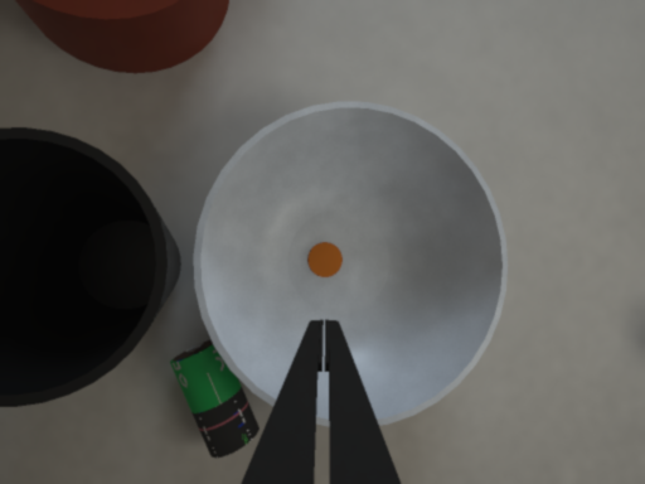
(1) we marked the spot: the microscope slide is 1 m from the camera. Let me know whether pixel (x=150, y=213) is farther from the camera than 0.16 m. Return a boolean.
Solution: False
